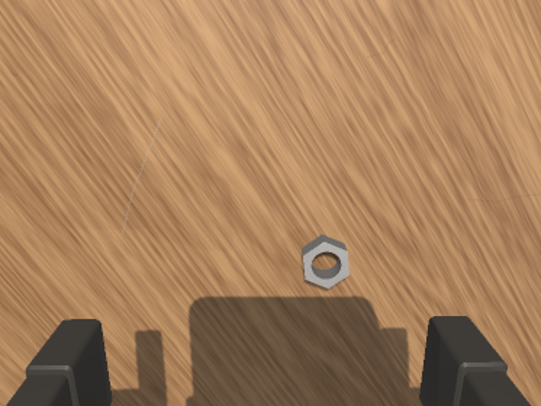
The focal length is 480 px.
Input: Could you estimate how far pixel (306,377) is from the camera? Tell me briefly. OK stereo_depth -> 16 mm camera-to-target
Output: 16 mm can't be right. It looks like about 15.5 cm.
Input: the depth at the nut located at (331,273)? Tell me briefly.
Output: The camera is 14.1 cm from the nut located at (331,273).
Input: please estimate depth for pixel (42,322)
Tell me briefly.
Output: Depth: 15 cm.
